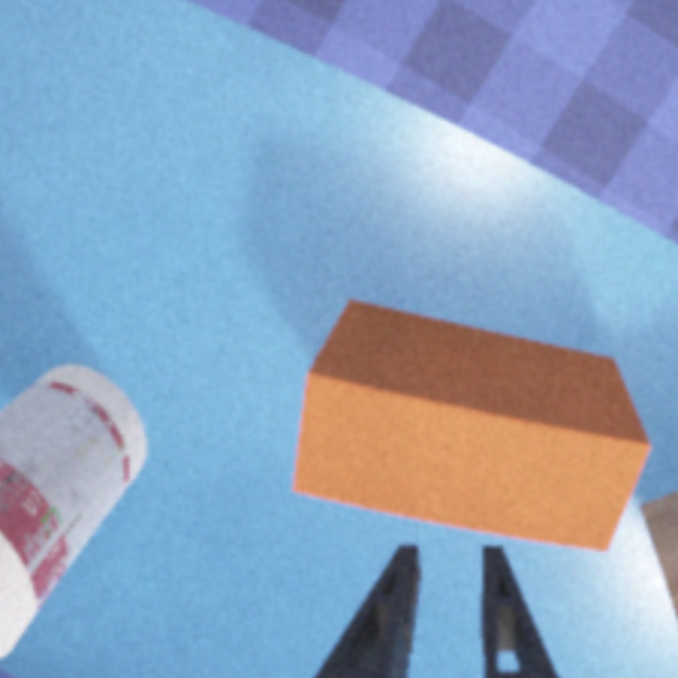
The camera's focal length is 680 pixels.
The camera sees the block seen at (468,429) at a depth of 17 centimeters.
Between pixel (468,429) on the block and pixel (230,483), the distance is 13 centimeters.
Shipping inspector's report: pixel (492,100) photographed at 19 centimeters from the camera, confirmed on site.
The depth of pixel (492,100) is 19 centimeters.
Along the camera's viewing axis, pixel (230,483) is 26 centimeters out.
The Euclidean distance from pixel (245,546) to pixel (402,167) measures 16 centimeters.
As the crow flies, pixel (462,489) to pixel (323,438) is 4 centimeters.
